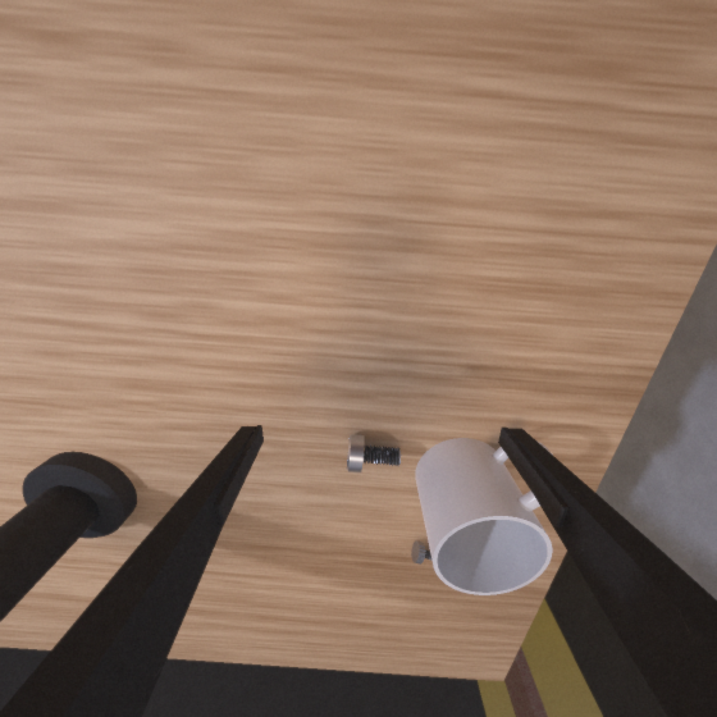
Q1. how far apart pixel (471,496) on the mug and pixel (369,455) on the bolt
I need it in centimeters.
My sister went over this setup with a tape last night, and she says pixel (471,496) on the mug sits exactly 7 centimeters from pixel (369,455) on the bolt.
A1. The answer is 7 centimeters.

